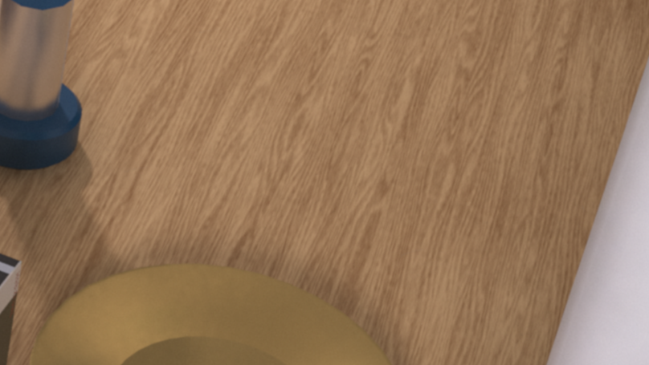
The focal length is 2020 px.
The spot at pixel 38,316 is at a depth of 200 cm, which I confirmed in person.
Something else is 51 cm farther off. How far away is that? 251 cm
